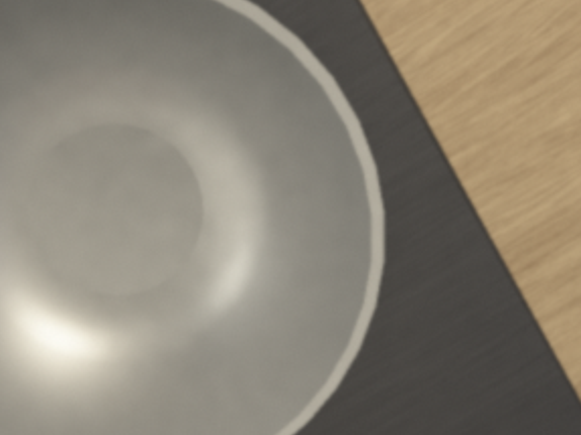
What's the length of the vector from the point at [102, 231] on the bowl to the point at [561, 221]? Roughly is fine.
roughly 98 cm
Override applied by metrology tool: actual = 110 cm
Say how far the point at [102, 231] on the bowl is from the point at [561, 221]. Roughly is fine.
110 cm
